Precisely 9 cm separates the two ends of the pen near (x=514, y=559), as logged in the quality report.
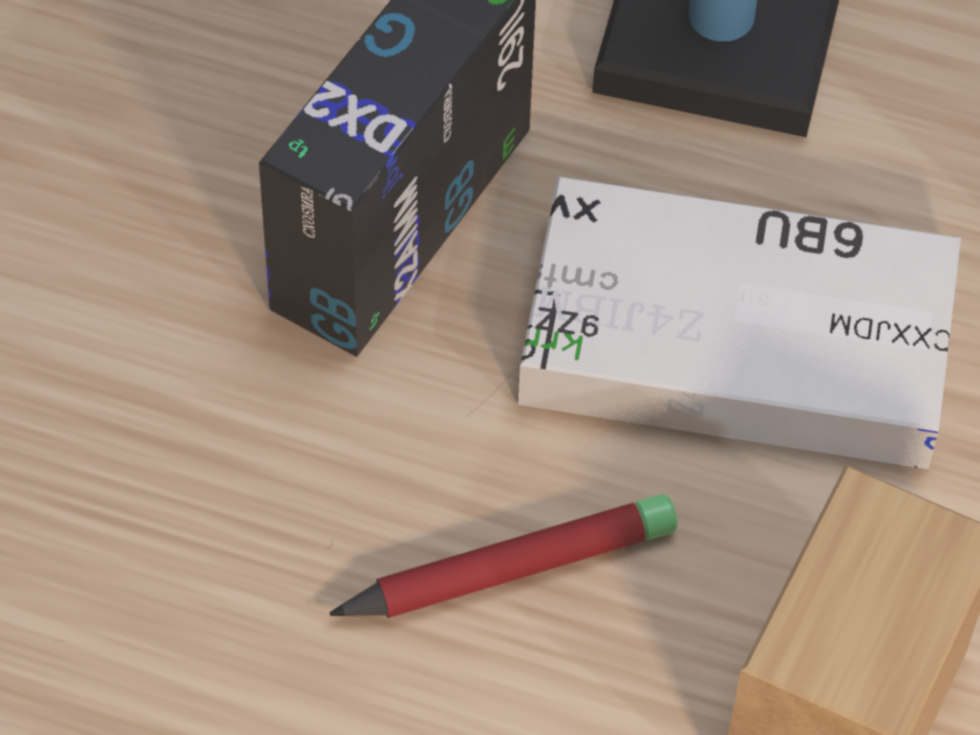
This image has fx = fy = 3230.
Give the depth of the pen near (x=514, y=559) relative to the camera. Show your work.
Physical size ≈ 9.0 cm (given)
Edge pixels: (329, 614), (675, 510)
Size in pixels = √((675 − 329)² + (614 − 510)²) = 361 px
Depth = focal length × physical size ÷ size in pixels = 3230 × 9.0 ÷ 361 = 80.5 cm
